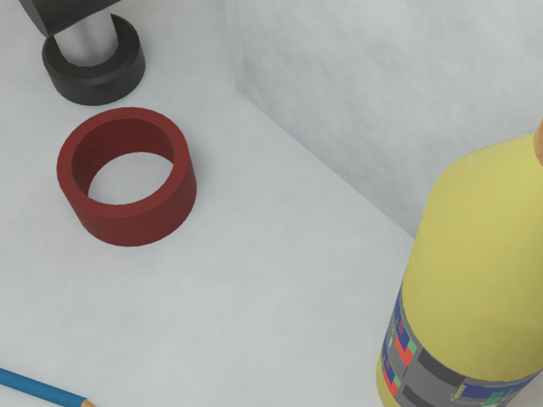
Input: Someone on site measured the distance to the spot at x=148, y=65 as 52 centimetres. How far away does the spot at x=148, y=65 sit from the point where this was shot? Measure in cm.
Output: 52 centimetres.
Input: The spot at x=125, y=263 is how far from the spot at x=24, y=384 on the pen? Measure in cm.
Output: 8.8 centimetres.
